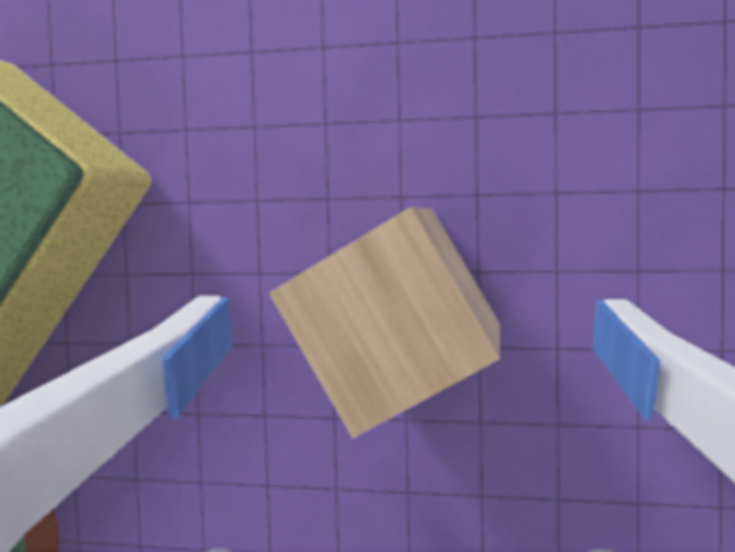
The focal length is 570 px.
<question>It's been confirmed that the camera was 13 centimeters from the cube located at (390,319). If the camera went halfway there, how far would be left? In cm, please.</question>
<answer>6.5 centimeters.</answer>
